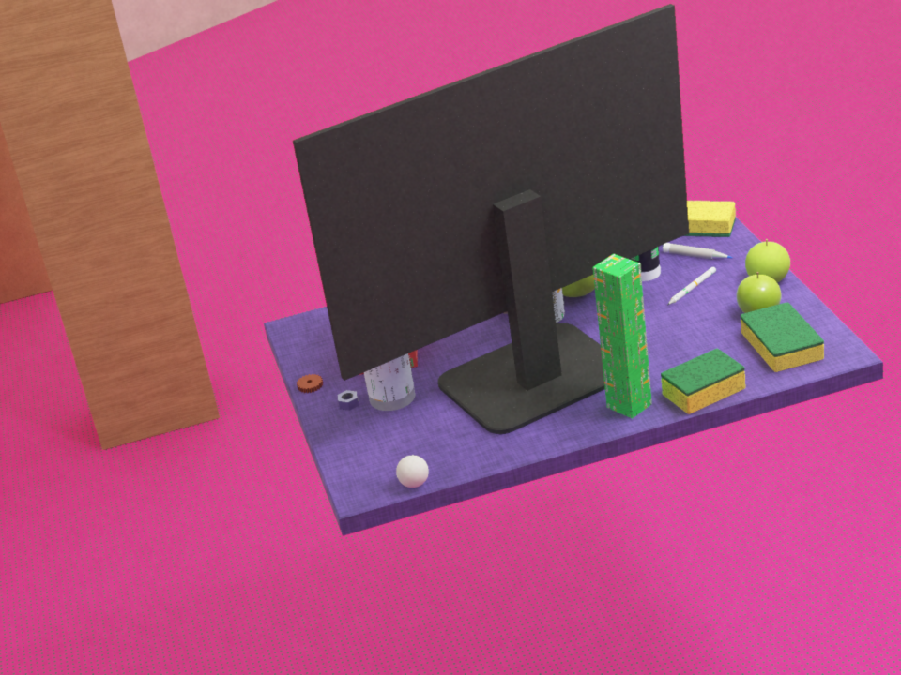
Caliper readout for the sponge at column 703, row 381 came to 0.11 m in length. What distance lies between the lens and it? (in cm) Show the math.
Real size = 11.0 cm (given)
Edges: (666, 397), (740, 364)
Size in pixels = √((740 − 666)² + (397 − 364)²) = 81 px
Focal length ≈ 1620 px
Depth = focal length × real size / size in pixels = 1620 × 11.0 / 81 = 220.0 cm
